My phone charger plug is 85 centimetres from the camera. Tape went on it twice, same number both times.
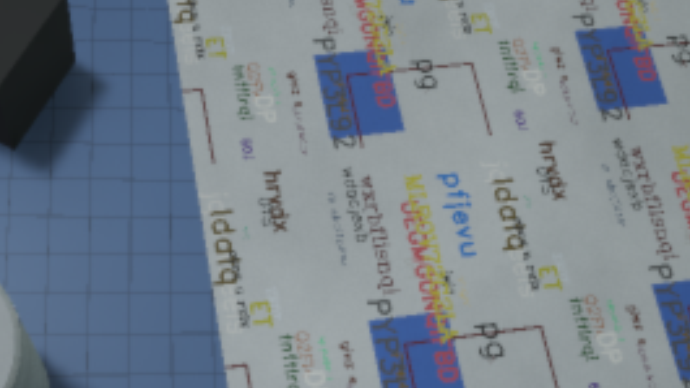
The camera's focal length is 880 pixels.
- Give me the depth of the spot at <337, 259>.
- 21.9 centimetres
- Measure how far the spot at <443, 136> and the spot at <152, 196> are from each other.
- 7.8 centimetres
